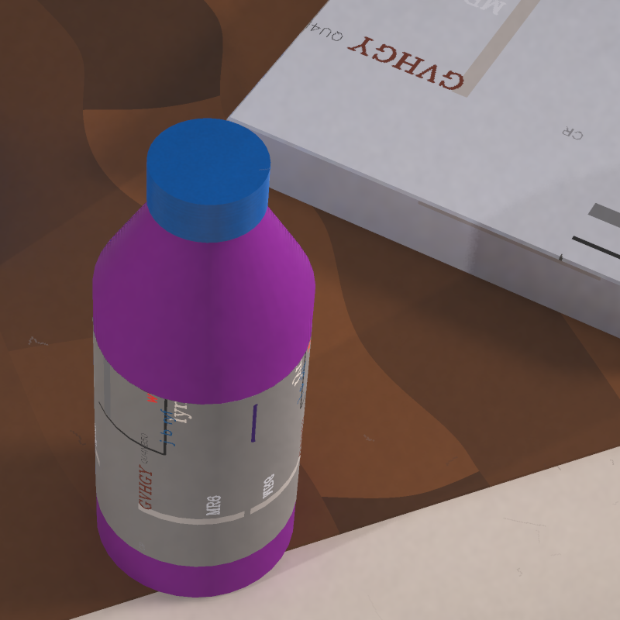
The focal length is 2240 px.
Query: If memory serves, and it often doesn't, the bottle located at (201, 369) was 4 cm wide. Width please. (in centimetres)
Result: 5.5
